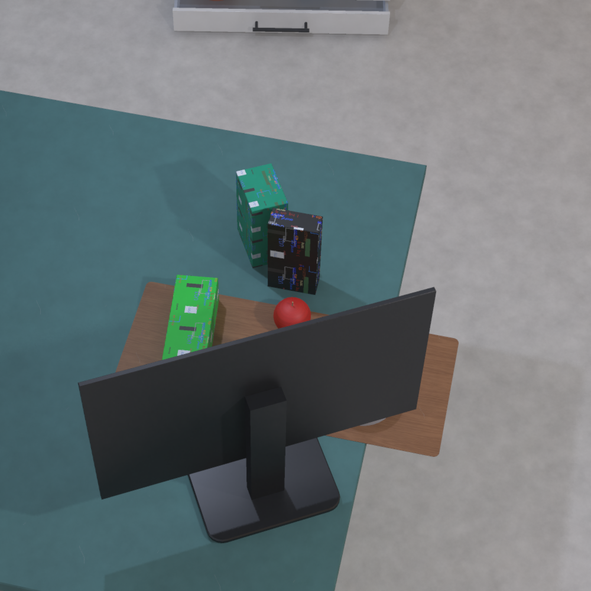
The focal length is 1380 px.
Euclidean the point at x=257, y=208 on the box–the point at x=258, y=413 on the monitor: 0.48m.
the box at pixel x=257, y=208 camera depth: 2.34m.
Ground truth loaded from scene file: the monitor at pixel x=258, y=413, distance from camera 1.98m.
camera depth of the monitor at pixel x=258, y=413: 1.98m.
